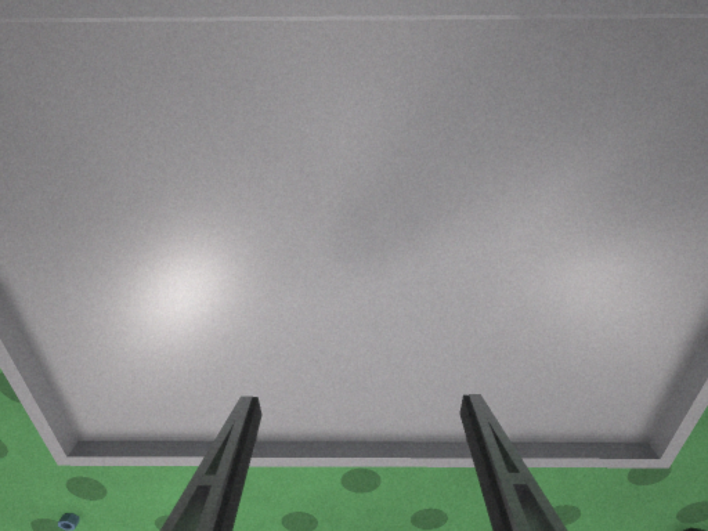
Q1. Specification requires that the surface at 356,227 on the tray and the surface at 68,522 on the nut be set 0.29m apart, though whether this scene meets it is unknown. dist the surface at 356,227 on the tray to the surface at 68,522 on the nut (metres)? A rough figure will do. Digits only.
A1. 0.26

